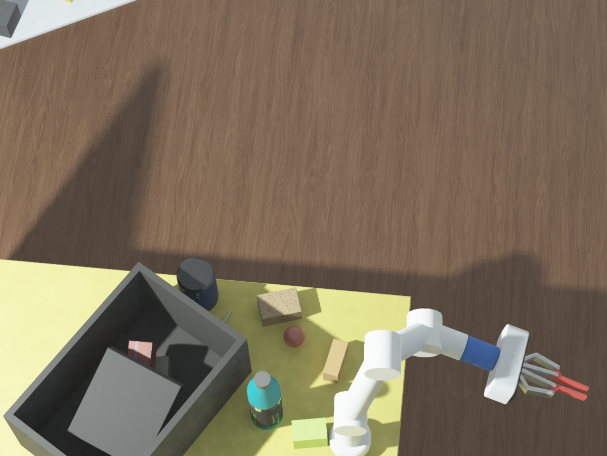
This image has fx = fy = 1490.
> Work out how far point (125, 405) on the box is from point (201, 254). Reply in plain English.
1.05 meters or so.
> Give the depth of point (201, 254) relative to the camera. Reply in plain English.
Estimated at 3.75 meters.
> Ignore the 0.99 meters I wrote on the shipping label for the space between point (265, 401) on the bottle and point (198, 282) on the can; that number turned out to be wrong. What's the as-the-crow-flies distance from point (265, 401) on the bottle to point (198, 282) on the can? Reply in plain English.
About 0.29 meters apart.
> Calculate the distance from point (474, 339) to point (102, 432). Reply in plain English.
Close to 0.72 meters.
